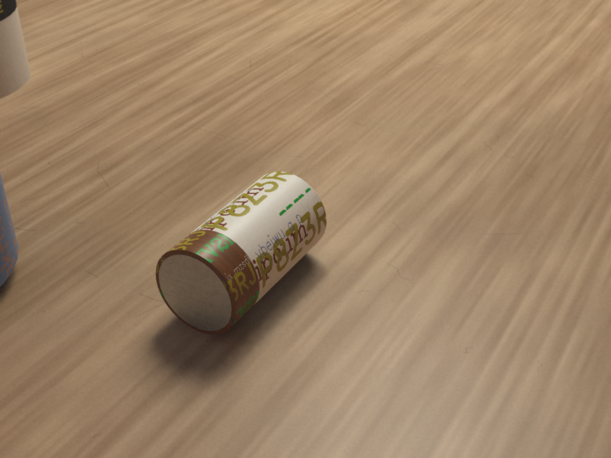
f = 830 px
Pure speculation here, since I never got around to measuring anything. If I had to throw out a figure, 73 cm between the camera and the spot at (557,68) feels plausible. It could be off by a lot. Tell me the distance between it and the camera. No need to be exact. 48 cm.
